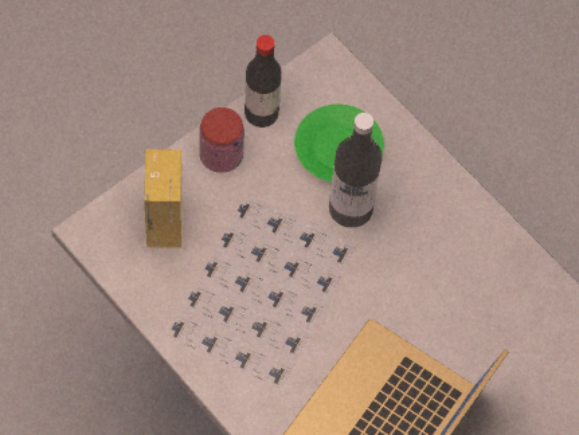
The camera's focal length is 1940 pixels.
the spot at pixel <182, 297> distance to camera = 323 cm.
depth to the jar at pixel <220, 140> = 324 cm.
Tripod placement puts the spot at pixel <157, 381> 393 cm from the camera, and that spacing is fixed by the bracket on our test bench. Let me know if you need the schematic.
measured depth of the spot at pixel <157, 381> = 393 cm.
